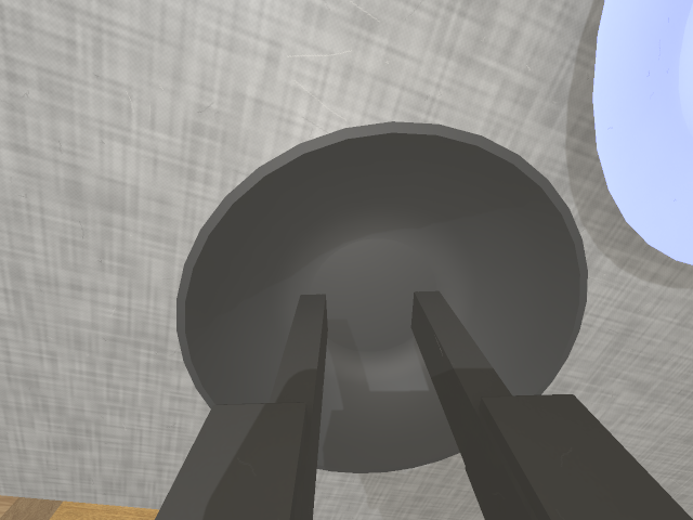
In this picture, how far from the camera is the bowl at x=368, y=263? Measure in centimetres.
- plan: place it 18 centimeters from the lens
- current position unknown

The distance between the lens and the bowl at x=368, y=263 is 13.4 cm.

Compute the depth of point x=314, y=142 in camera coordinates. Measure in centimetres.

Measured from the camera, point x=314, y=142 is 7.9 cm away.

